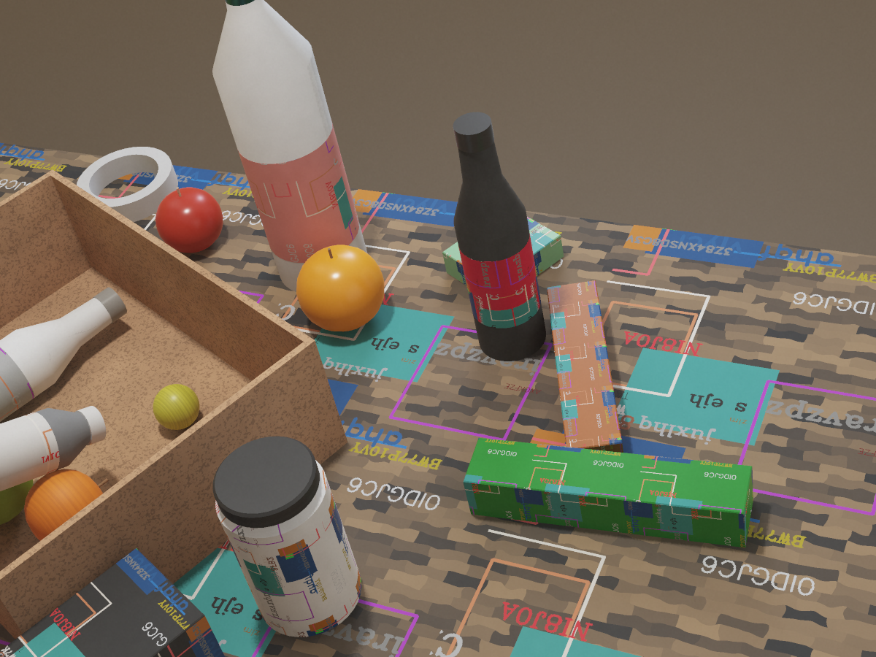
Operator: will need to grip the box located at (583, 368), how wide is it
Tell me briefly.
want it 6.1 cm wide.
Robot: Just about 4.3 cm.
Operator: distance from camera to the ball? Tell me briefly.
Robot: 118.5 cm.
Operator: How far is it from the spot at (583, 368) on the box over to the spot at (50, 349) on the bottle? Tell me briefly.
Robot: Somewhere around 48.3 cm.
